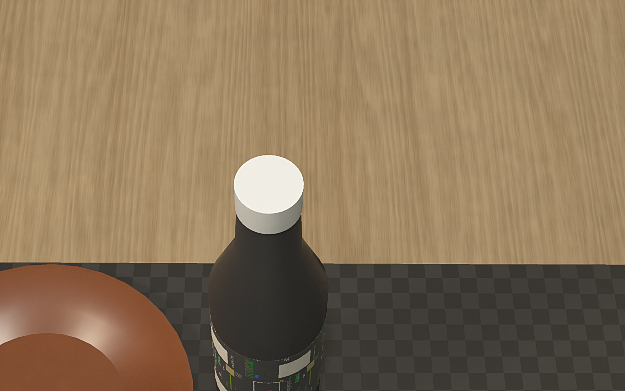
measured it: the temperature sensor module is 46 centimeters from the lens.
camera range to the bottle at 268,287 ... 54.9 centimeters
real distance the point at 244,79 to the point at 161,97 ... 14 centimeters
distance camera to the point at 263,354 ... 58.3 centimeters
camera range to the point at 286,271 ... 54.6 centimeters
